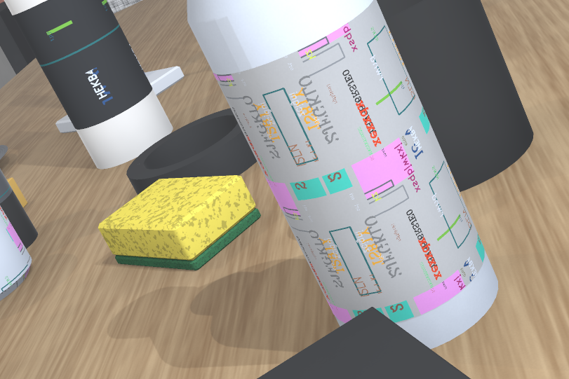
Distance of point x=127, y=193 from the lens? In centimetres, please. roughly 72.3 cm
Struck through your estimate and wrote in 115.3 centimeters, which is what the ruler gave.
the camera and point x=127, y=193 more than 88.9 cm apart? yes
